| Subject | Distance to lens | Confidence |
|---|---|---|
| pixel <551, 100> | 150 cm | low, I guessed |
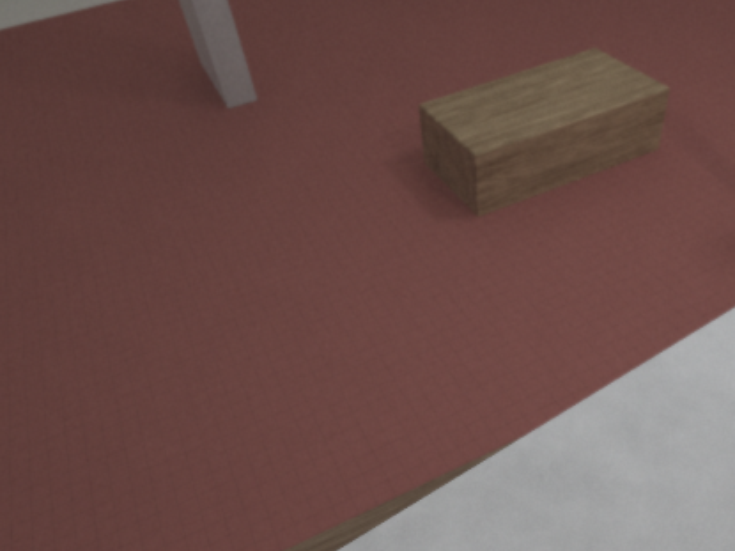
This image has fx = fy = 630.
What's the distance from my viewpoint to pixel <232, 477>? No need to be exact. 135 cm
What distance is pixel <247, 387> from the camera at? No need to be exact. 154 cm
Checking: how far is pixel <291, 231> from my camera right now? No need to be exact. 201 cm
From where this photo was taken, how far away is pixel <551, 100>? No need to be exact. 196 cm
